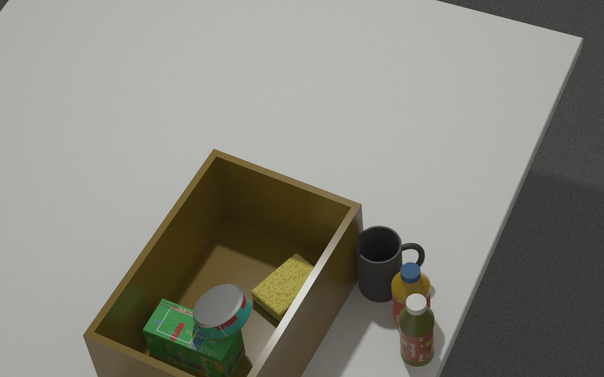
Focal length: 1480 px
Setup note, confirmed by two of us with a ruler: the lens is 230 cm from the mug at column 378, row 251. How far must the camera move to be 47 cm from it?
183 cm.
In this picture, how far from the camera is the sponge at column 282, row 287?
Roughly 229 cm.
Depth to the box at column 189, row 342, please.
Roughly 219 cm.
